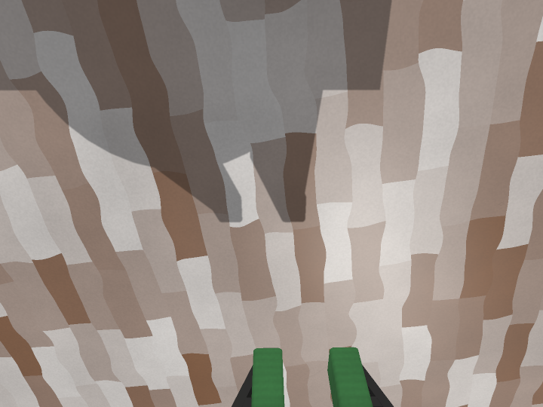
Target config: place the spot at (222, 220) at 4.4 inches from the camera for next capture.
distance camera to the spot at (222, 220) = 5 inches
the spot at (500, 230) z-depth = 5.1 inches
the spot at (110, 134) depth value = 4.4 inches
